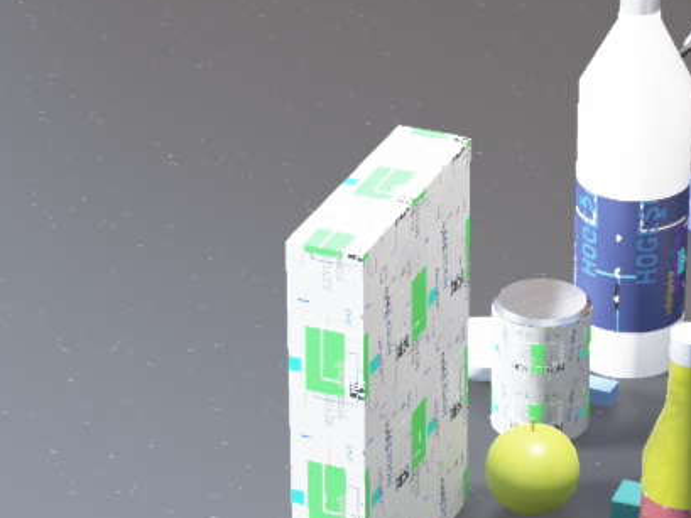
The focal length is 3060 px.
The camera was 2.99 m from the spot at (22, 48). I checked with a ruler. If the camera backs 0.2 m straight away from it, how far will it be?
3.19 m
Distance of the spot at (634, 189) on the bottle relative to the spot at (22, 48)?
Roughly 0.87 m
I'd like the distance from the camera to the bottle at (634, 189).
Roughly 2.32 m
